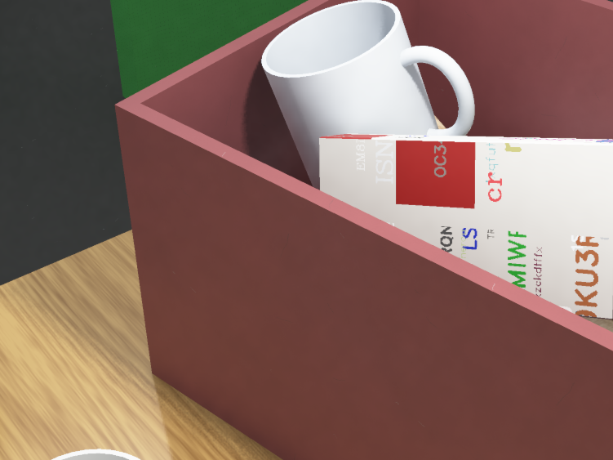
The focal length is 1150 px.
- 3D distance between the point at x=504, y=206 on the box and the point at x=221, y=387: 24.3 cm
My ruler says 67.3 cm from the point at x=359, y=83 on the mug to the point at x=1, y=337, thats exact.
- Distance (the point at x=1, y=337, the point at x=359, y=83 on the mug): 67.3 cm
